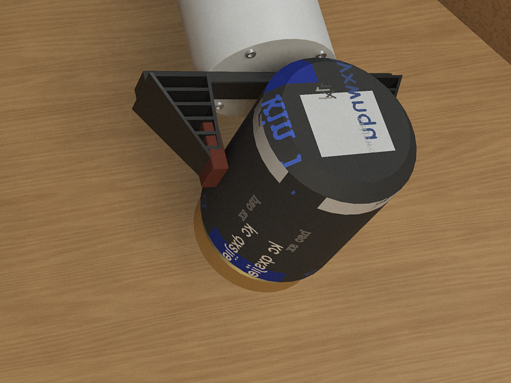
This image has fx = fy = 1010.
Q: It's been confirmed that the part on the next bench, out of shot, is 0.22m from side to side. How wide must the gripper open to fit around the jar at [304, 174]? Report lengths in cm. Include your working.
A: Distance ≈ 40.8 cm
Opposite edges: (234, 134), (367, 222)
Size in pixels = √((367 - 234)² + (222 - 134)²) = 159 px
Actual size = distance · size in pixels / focal length = 40.8 · 159 / 1010 = 6.4 cm
